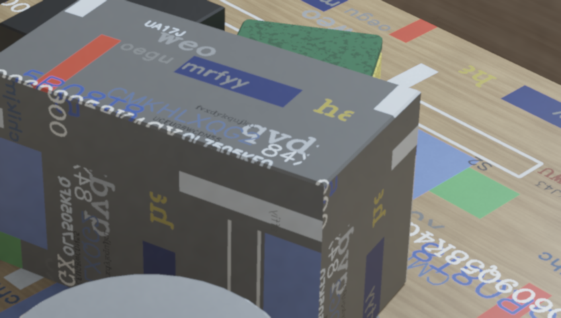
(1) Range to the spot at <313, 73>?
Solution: Around 0.559 metres.
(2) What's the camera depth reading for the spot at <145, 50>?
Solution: Looks like 0.57 metres.
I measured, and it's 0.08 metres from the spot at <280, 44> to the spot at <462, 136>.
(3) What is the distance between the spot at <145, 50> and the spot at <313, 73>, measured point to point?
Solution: It comes to 0.057 metres.
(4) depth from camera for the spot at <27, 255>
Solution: The depth is 0.588 metres.
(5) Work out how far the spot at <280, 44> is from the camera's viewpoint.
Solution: The depth is 0.678 metres.
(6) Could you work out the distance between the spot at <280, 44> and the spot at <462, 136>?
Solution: Straight line: 0.08 metres.
